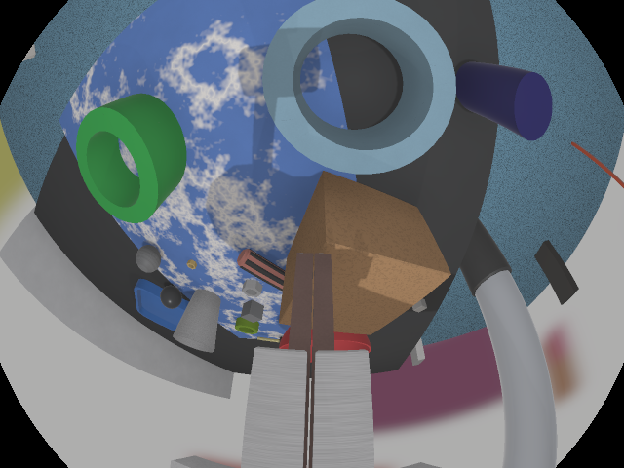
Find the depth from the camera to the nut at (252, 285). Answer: 27.8 centimetres
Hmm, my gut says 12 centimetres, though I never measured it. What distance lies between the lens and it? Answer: 27.8 centimetres
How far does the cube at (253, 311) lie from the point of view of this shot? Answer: 31.5 centimetres
